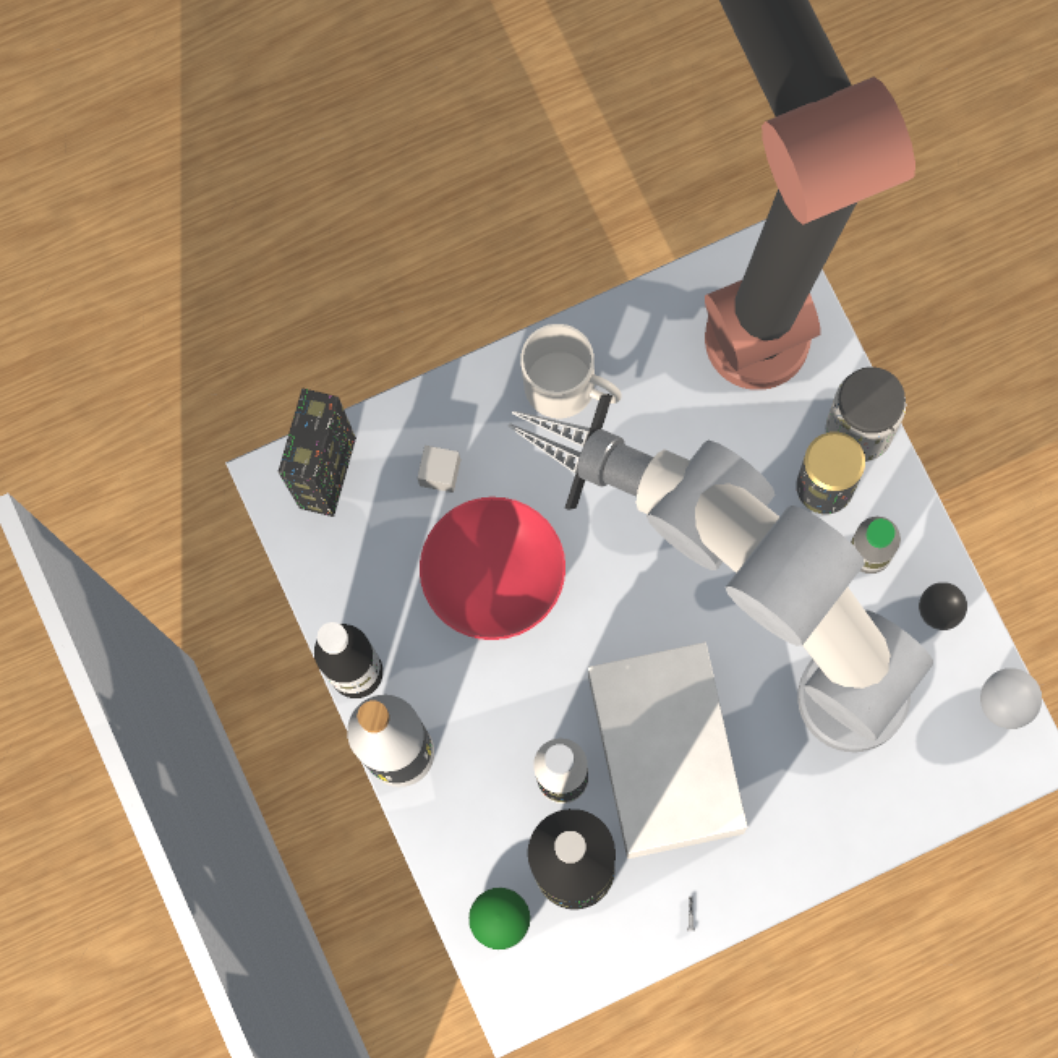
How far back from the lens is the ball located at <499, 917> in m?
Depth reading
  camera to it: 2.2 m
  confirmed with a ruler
2.2
